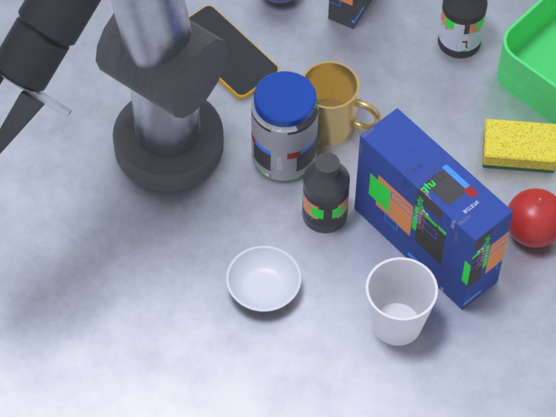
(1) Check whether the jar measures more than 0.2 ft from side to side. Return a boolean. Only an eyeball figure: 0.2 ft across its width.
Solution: true
